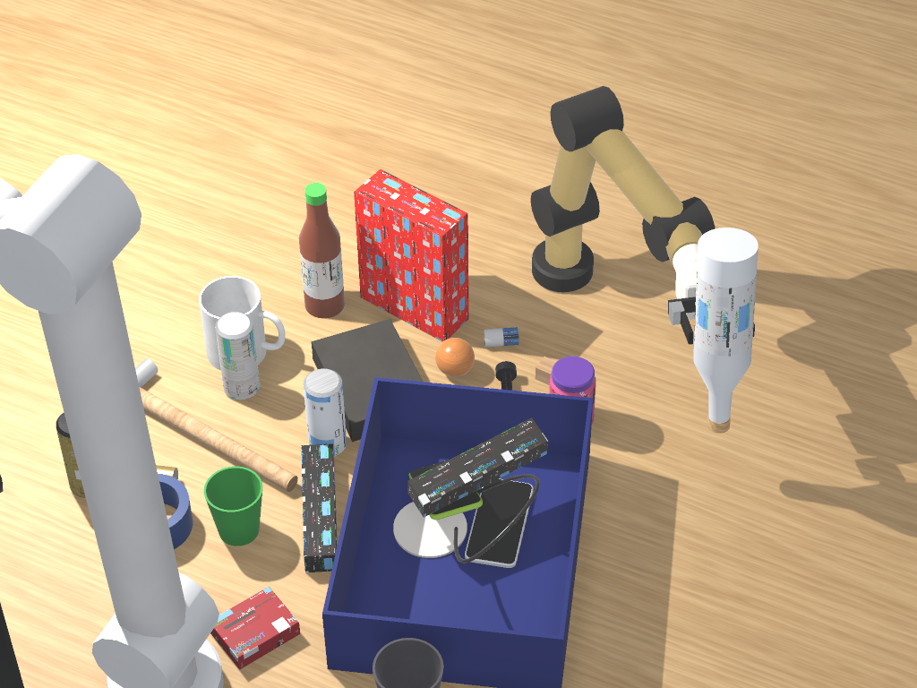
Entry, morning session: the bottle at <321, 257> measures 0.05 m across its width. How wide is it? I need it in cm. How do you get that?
Real span = 5.0 cm (from the question)
So the width is 5.0 cm.
